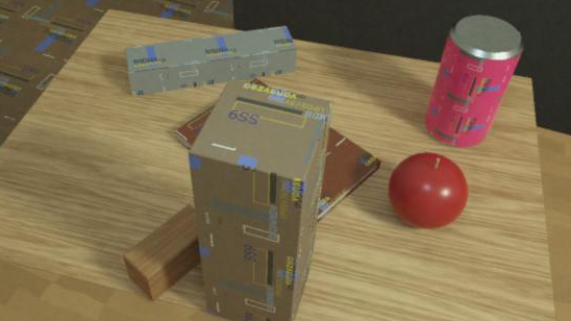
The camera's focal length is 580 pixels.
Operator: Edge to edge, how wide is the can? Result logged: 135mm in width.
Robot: 135mm
